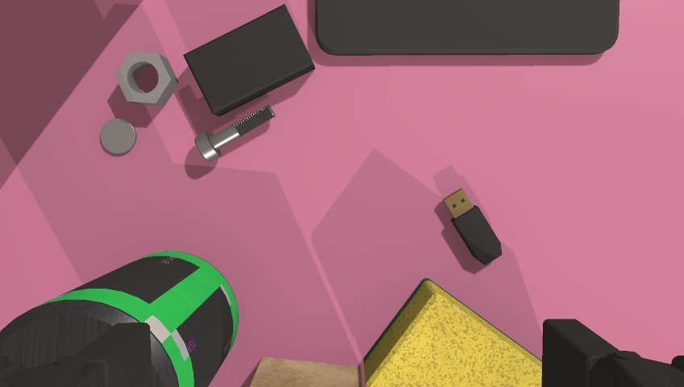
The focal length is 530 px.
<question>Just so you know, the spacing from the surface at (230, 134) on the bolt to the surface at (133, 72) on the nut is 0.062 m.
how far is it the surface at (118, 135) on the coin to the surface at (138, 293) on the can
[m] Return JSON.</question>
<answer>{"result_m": 0.115}</answer>
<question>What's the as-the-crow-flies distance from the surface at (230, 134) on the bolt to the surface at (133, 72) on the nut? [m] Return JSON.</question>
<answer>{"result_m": 0.062}</answer>
